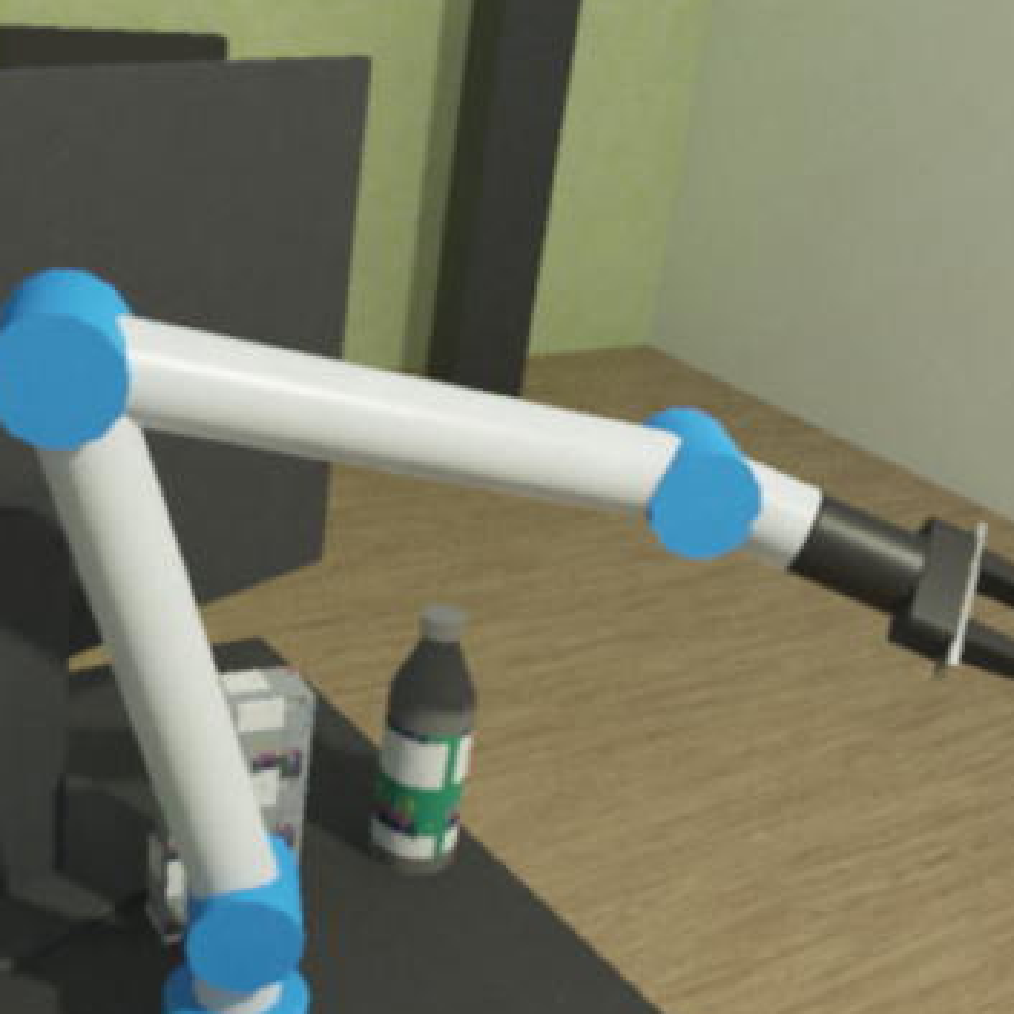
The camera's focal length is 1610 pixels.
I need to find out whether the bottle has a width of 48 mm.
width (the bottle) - 61 mm
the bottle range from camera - 1098 mm
